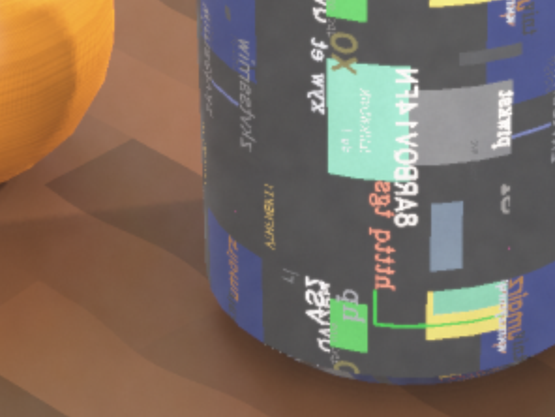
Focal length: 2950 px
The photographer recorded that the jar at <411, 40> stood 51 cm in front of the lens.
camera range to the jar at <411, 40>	51 cm
